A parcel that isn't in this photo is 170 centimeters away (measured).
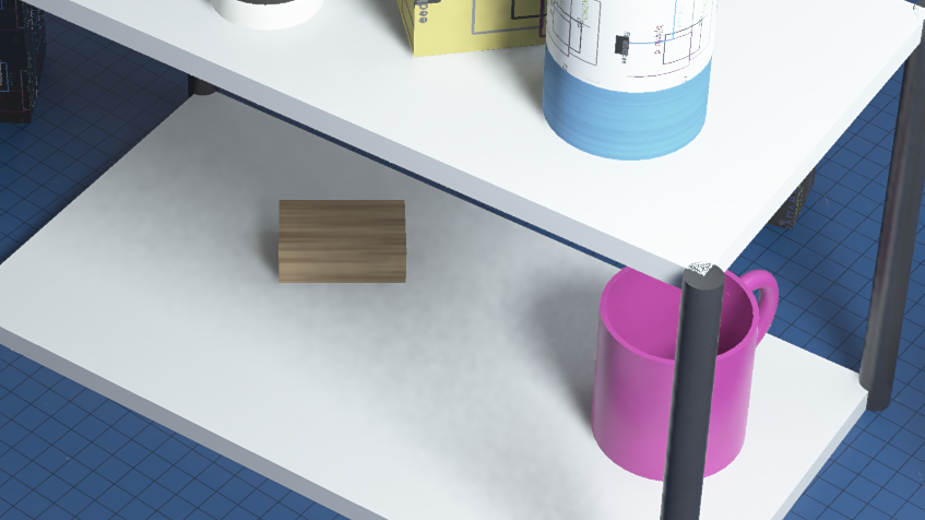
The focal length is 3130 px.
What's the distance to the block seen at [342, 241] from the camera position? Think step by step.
True size ≈ 6.9 cm
Endpoints: (279, 241), (405, 241)
Size in the image = 405 - 279 = 126 px
Depth = focal length * true size / size in the image = 3130 * 6.9 / 126 = 171.4 cm
